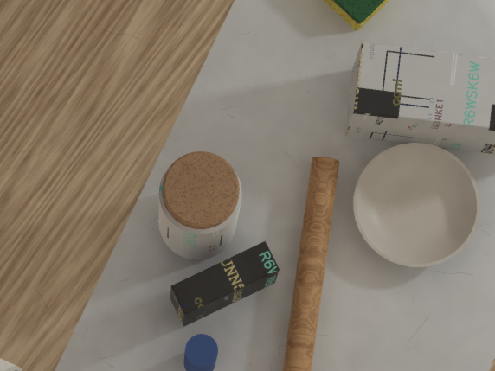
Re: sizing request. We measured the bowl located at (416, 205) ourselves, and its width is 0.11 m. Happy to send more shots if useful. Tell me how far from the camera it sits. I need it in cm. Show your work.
Actual span = 11.0 cm (given)
Opposite edges: (353, 204), (479, 204)
Span in the image = 479 - 353 = 126 px
Focal length: about 2180 px
Depth = focal length * actual span / span in the image = 2180 * 11.0 / 126 = 190.3 cm
